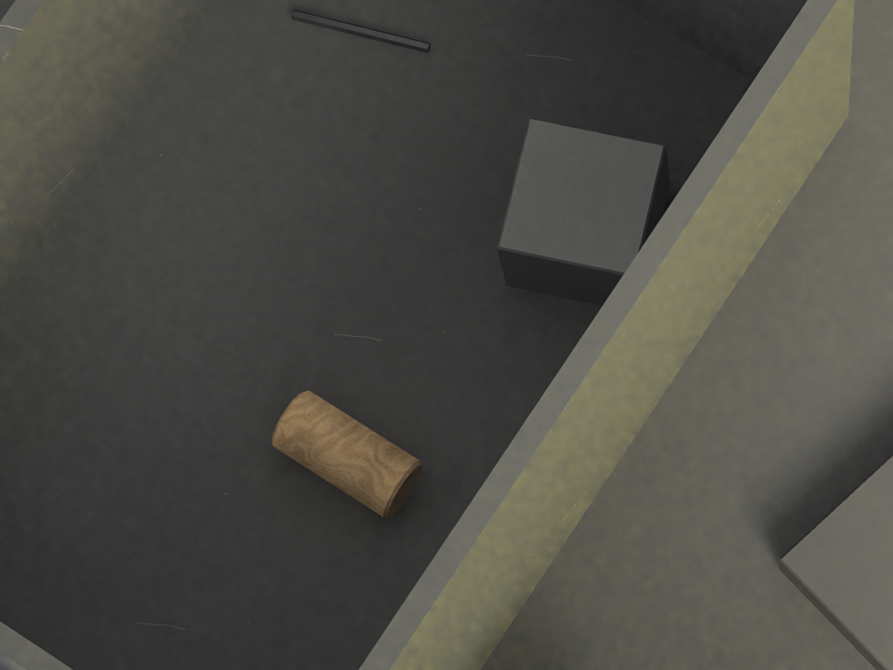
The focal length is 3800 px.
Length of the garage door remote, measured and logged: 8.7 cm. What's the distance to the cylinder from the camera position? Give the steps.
True span ~ 6.0 cm
Edges: (283, 413), (409, 493)
Span in the image = sqrt((409 - 283)**2 + (493 - 413)**2) = 149 px
Depth = focal length * true span / span in the image = 3800 * 6.0 / 149 = 153.0 cm
